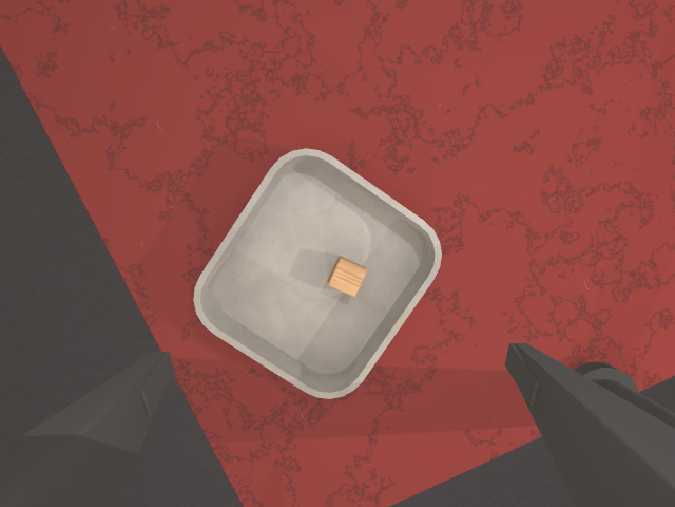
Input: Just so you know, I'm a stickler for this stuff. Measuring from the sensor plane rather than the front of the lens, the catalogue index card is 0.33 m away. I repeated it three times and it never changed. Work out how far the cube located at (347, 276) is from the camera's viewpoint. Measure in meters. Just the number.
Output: 0.387
